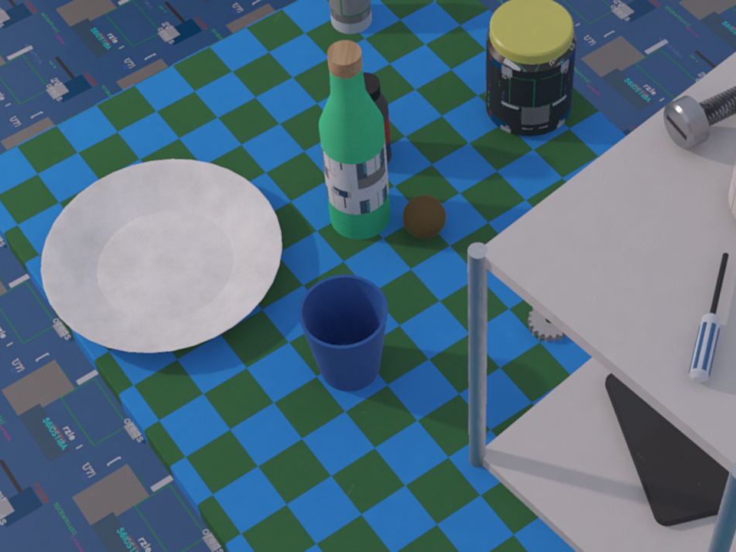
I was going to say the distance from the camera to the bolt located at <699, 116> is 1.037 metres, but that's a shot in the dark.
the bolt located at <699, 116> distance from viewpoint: 1.123 metres
